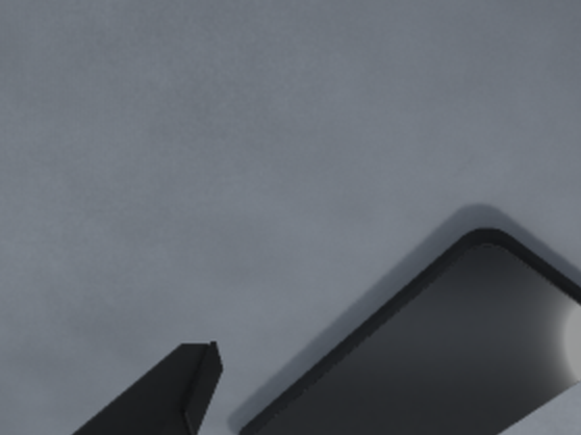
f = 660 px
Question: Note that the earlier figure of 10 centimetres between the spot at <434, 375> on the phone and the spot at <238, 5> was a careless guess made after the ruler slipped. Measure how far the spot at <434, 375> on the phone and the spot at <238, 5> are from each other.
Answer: Approx. 14 centimetres

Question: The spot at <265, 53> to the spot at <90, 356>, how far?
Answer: Approx. 14 centimetres

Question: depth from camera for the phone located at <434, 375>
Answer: Approx. 23 centimetres

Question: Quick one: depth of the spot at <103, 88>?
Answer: Approx. 20 centimetres

